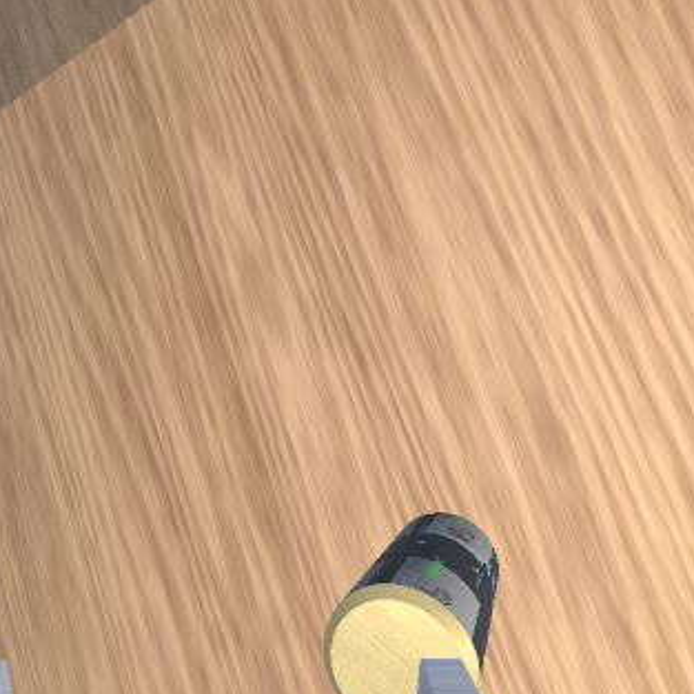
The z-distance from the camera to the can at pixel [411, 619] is 21 centimetres.
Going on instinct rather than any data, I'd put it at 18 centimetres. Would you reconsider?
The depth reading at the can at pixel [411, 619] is 21 centimetres.
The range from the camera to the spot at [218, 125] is 39 centimetres.
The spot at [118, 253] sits 41 centimetres from the camera.
